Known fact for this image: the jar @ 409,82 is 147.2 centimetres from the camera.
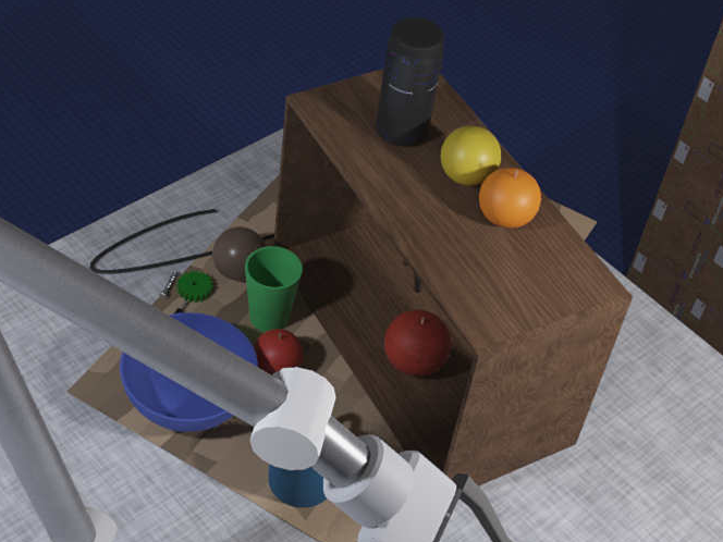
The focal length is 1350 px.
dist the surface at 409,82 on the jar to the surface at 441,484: 50.6 centimetres
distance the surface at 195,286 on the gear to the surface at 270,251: 12 centimetres
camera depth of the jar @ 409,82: 147.2 centimetres
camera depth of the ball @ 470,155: 146.9 centimetres
